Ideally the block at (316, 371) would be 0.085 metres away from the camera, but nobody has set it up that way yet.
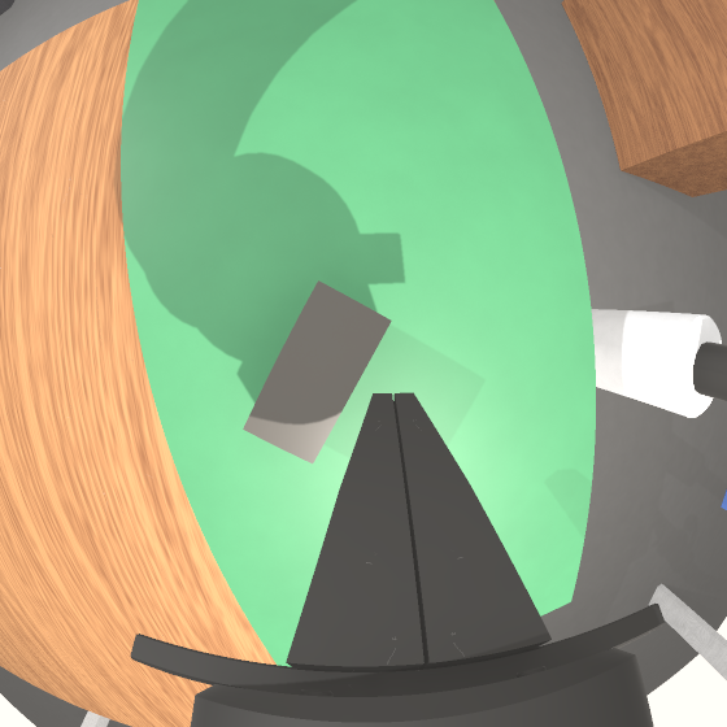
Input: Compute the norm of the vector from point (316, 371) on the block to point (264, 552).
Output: 0.137 metres
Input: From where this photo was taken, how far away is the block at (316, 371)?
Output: The block at (316, 371) sits about 0.148 metres away.
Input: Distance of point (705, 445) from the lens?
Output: It's about 1.018 metres away.
